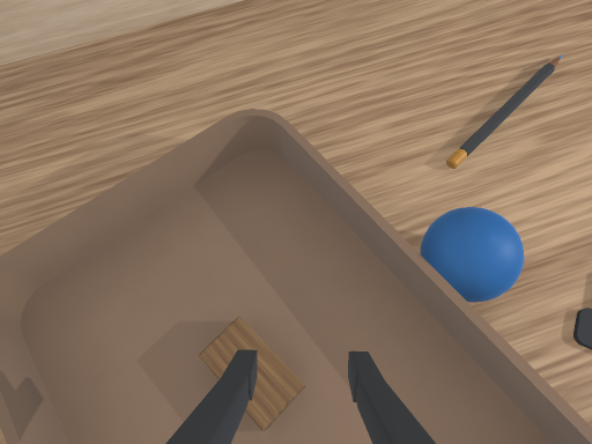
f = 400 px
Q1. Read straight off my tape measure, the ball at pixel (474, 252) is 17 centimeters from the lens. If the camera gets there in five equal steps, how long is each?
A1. 3.4 centimeters.

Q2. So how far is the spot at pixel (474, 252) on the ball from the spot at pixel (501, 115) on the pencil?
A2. ~12 centimeters.

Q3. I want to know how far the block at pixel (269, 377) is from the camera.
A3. ~17.7 centimeters.

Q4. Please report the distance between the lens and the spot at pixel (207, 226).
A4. ~22.8 centimeters.

